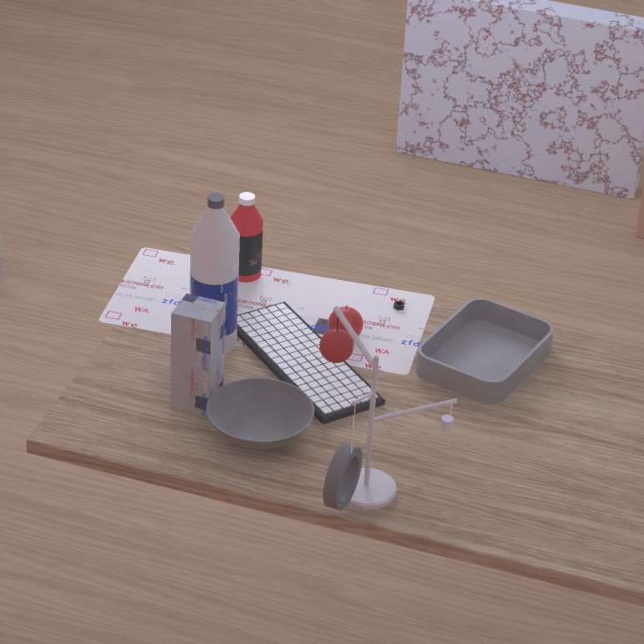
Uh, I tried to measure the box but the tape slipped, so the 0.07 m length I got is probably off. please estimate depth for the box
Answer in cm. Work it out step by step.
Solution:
Real size ≈ 21.4 cm
Endpoints: (195, 413), (198, 296)
Apparent size = √((198 - 195)² + (413 - 296)²) = 117 px
Focal length ≈ 2000 px
Distance = focal length · real size / apparent size = 2000 · 21.4 / 117 = 365.8 cm
